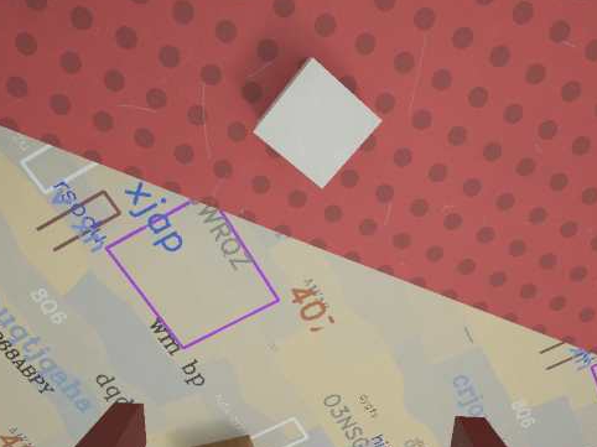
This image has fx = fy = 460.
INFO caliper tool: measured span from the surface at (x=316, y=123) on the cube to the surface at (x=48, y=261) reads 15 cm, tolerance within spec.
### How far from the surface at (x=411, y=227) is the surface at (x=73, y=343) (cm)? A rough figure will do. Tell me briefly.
Straight line: 18 cm.

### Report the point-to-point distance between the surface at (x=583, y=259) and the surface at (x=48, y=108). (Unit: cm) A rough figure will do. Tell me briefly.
Straight line: 26 cm.

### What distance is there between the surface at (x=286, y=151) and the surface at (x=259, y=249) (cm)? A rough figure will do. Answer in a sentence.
I get 7 cm.

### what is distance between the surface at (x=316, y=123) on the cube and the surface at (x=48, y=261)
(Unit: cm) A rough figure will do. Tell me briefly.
Straight line: 15 cm.

